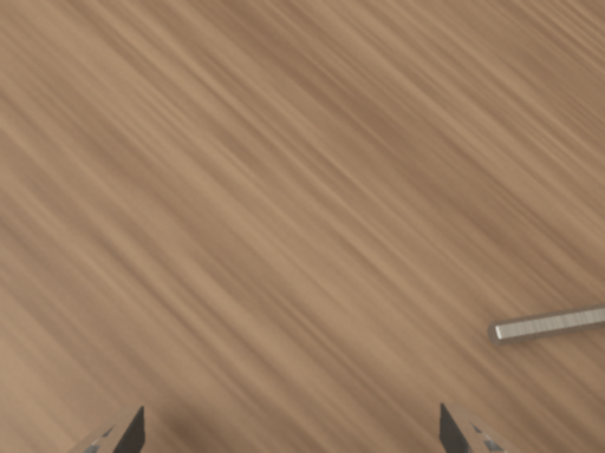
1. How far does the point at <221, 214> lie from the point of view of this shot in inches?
6 inches
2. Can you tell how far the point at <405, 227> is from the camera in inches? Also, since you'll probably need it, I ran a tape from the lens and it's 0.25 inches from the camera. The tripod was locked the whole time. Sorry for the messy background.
Roughly 6.4 inches. The 0.25 inches figure must have the wrong number or unit.
